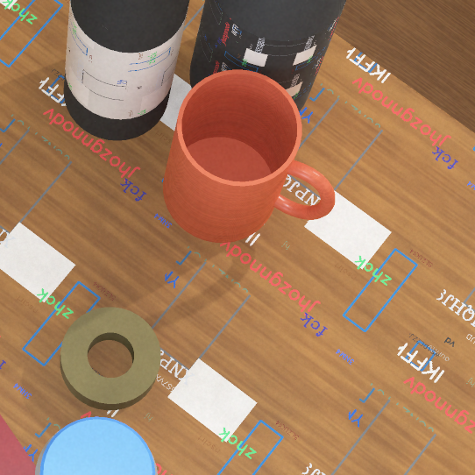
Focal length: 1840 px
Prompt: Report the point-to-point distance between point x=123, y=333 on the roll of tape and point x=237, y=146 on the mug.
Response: about 17 cm

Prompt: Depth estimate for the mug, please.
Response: about 131 cm

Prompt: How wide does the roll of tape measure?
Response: about 7 cm

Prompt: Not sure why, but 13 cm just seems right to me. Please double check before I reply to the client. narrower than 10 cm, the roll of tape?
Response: yep

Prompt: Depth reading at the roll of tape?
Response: about 126 cm

